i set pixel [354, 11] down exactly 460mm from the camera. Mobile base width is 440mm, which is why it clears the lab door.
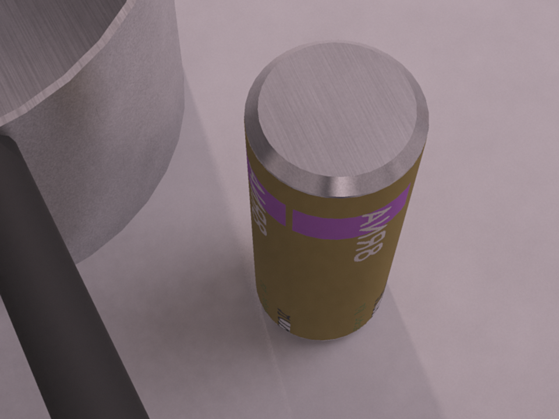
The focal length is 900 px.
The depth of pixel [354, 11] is 460mm.
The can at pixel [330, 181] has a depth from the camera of 258mm.
